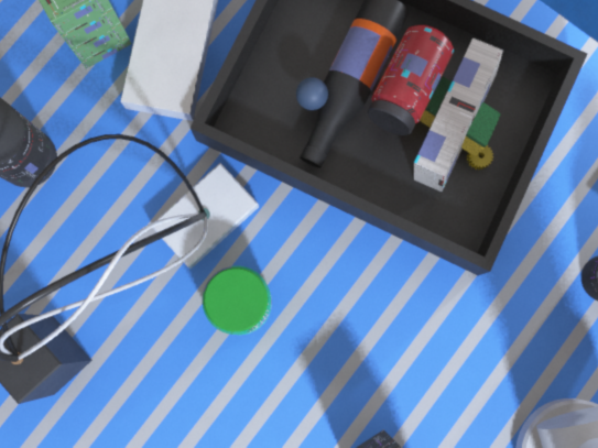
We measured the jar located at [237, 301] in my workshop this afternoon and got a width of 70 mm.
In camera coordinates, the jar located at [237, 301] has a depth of 956 mm.
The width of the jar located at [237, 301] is 70 mm.
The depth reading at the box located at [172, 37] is 1059 mm.
